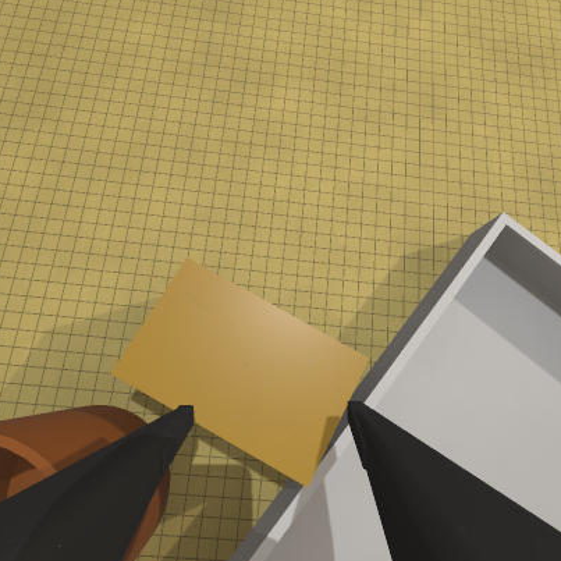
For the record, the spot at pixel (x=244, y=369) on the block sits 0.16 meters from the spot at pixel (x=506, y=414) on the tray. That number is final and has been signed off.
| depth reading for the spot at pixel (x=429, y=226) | 0.26 meters. |
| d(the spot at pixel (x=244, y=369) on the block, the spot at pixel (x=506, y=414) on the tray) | 0.16 meters. |
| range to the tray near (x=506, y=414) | 0.23 meters. |
